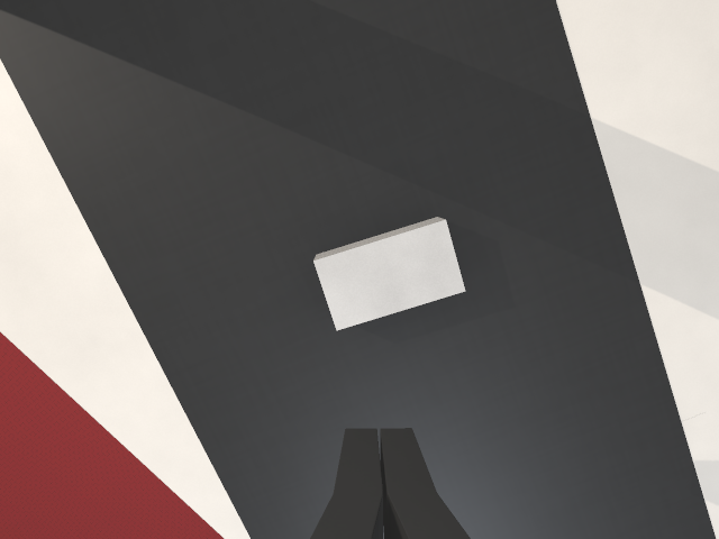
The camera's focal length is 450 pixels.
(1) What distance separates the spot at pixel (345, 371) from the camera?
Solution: 25.3 centimetres
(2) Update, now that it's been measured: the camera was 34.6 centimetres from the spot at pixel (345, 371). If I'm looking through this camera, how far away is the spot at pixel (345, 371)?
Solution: 34.6 centimetres
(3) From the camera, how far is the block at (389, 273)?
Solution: 30.3 centimetres
